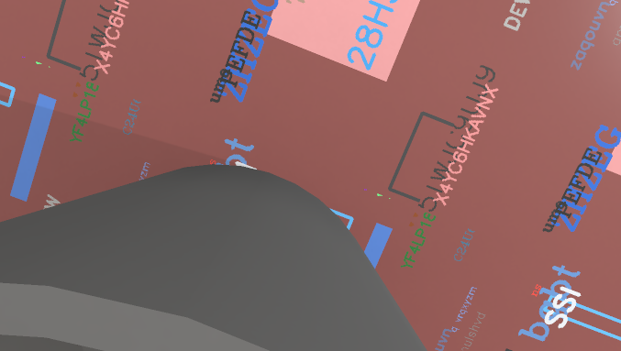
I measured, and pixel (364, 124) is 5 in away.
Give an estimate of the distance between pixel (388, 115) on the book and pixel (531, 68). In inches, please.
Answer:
The 3D distance between pixel (388, 115) on the book and pixel (531, 68) comes to 1 in.
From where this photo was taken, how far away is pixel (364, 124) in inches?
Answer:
Relative to the camera, pixel (364, 124) sits at a depth of 5 in.
